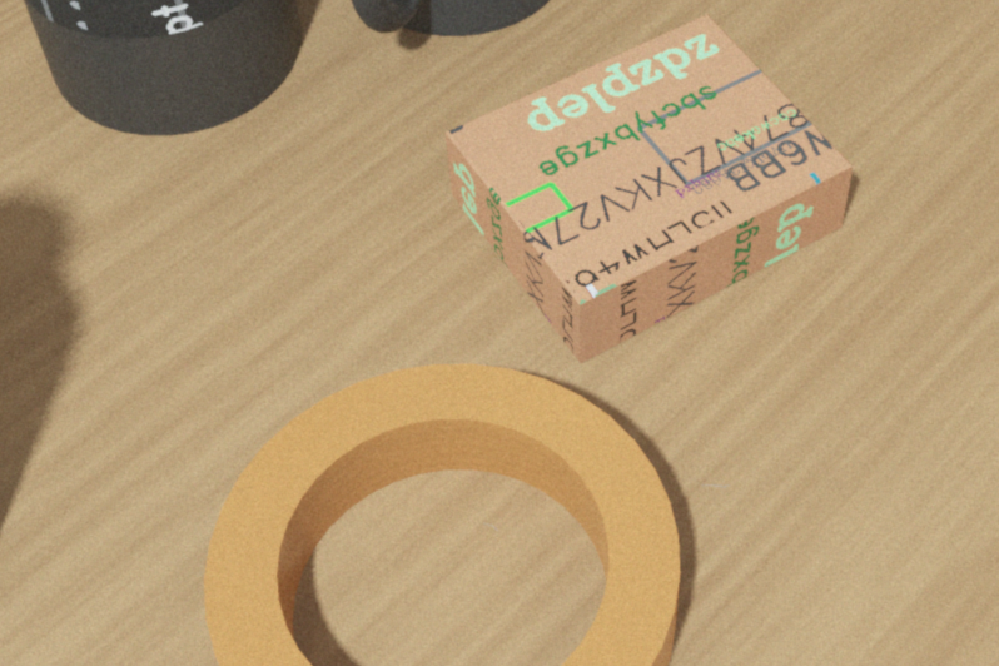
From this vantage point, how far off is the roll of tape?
40.7 cm
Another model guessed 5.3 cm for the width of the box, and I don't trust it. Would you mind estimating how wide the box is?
9.2 cm
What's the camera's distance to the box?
44.5 cm
